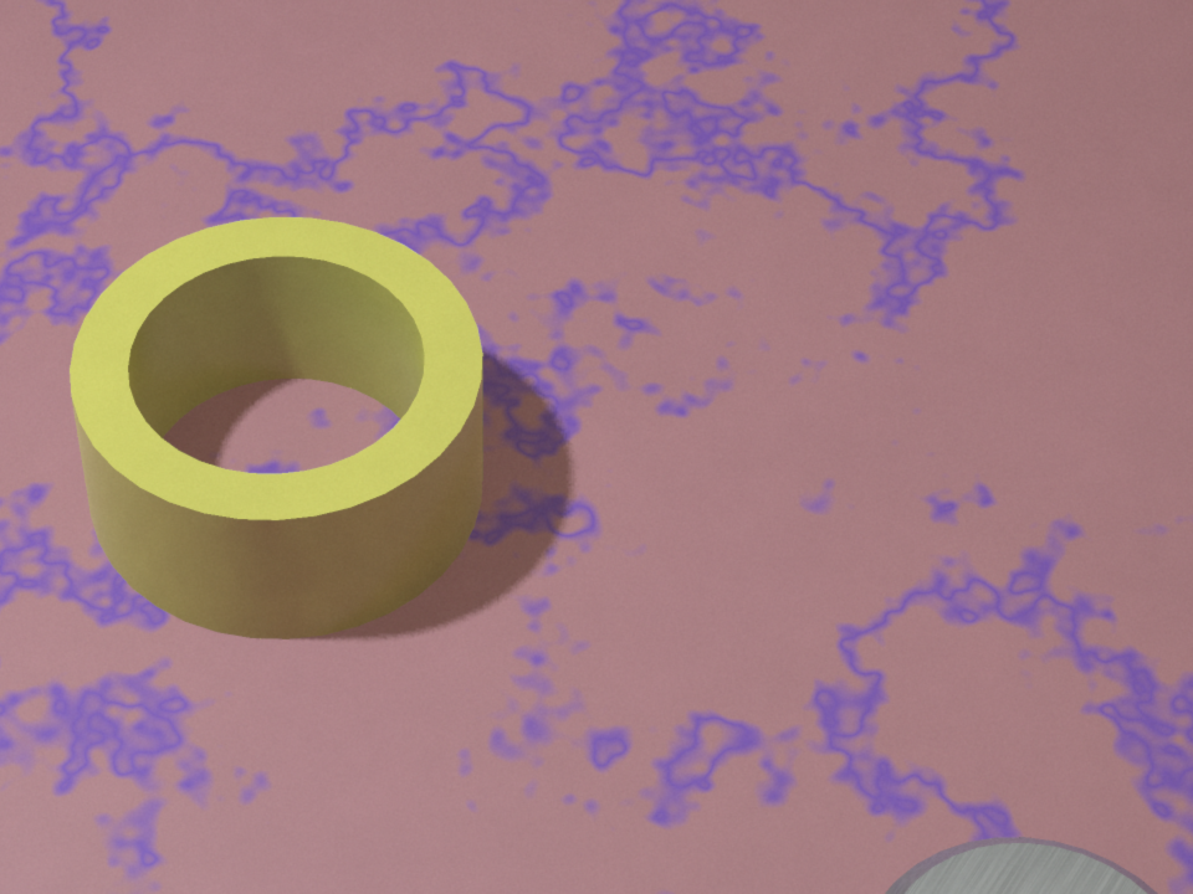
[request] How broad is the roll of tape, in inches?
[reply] 4
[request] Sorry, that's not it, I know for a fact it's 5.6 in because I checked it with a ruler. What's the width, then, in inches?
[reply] 5.6
